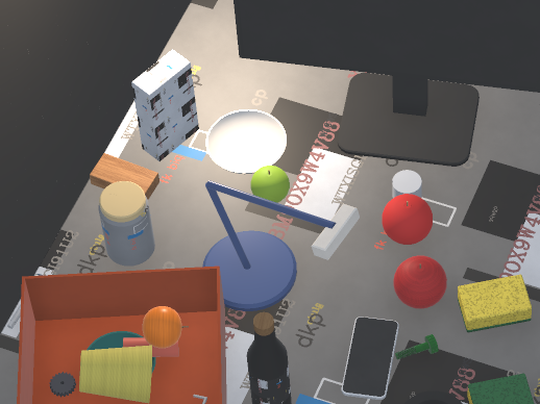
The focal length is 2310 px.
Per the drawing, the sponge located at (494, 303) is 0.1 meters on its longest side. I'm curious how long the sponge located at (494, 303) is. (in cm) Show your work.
Real span = 10.0 cm, as given
So the length is 10.0 cm.
